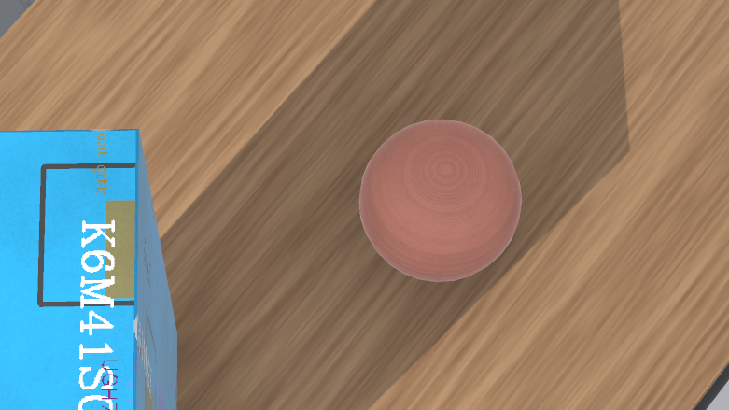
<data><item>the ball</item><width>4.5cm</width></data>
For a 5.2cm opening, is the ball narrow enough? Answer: yes
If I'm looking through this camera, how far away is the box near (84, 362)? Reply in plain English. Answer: The camera is 40.3cm from the box near (84, 362).
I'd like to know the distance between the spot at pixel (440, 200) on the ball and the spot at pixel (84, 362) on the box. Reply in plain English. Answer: 15.4cm
